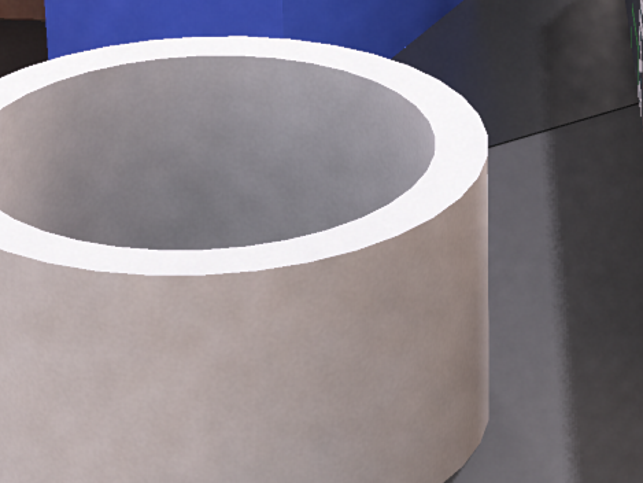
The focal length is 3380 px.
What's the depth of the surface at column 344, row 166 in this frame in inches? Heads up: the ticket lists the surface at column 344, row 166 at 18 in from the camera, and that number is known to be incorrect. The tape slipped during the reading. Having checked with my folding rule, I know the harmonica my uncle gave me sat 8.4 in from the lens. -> 22.9 in
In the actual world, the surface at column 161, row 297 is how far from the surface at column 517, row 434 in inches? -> 3.1 in
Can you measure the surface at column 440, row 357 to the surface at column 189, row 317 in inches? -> 1.8 in
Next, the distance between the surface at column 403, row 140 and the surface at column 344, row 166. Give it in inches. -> 0.7 in
